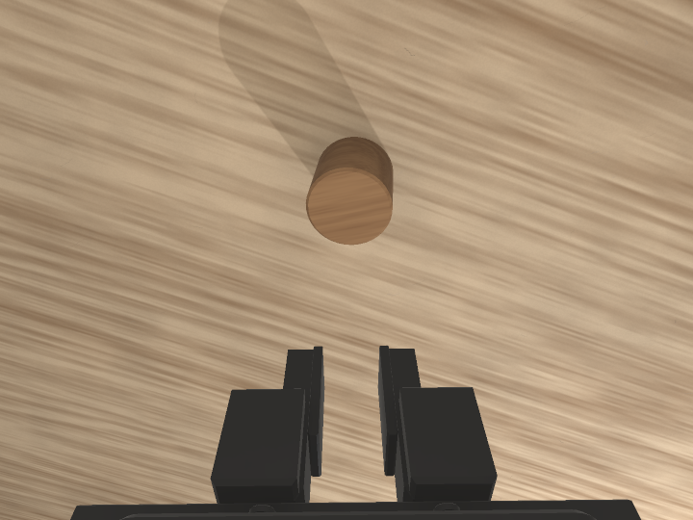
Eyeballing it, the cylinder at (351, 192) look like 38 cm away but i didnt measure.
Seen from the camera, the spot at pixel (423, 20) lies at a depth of 22 cm.
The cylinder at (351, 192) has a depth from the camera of 23 cm.
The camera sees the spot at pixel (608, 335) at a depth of 31 cm.
